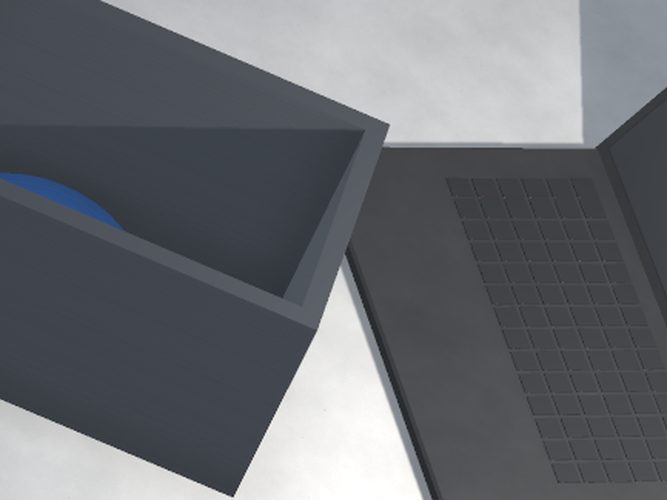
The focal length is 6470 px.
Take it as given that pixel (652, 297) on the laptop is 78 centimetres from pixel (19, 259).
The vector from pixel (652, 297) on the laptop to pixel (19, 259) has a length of 78 centimetres.
